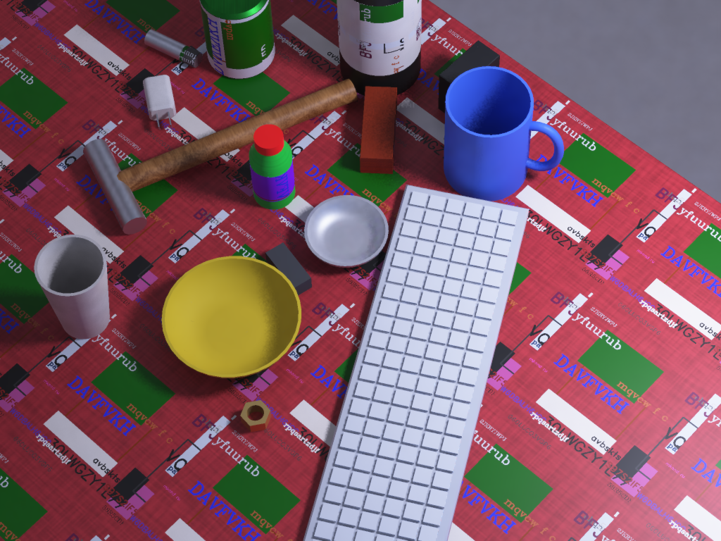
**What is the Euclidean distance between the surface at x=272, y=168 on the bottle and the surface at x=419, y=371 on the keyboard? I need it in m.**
about 0.26 metres

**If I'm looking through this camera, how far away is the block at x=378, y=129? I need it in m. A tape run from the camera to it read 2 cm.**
I think there's been a mix-up: it looks like 2 metres, not 2 cm.

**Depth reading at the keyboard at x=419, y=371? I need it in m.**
about 1.87 metres

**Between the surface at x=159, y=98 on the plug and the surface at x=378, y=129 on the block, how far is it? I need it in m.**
about 0.24 metres

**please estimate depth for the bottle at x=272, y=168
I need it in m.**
about 1.93 metres

